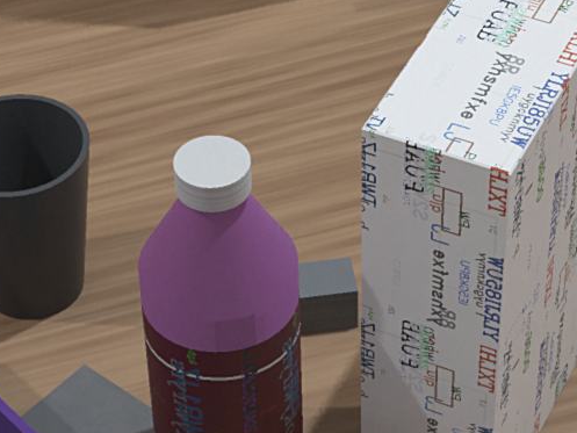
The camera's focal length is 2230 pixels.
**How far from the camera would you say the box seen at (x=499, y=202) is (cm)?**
approximately 83 cm

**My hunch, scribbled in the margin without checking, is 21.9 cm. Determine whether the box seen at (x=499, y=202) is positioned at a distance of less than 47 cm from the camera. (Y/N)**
N

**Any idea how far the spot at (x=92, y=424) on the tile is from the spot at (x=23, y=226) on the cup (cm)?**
approximately 9.4 cm

